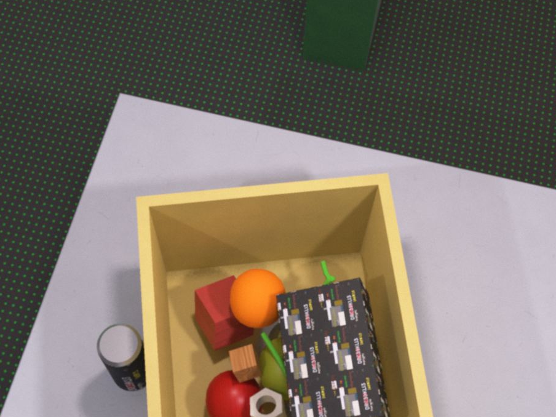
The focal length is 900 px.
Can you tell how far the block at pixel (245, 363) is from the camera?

1.092 m

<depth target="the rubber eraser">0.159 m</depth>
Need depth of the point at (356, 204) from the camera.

1.117 m

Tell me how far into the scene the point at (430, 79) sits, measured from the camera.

2.214 m

